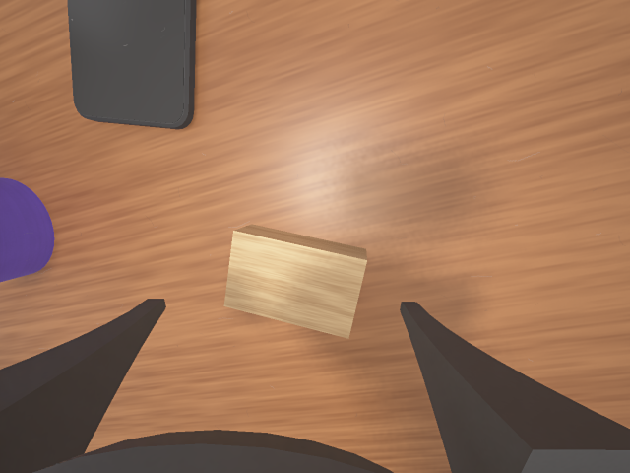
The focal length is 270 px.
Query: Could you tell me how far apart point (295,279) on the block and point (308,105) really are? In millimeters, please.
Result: 90 millimeters
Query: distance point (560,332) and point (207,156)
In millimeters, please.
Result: 214 millimeters
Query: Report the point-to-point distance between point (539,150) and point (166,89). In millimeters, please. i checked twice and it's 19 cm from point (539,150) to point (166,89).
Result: 190 millimeters
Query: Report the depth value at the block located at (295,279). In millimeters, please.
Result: 137 millimeters
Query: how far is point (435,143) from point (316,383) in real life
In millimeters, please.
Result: 156 millimeters
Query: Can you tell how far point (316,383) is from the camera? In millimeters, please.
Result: 173 millimeters
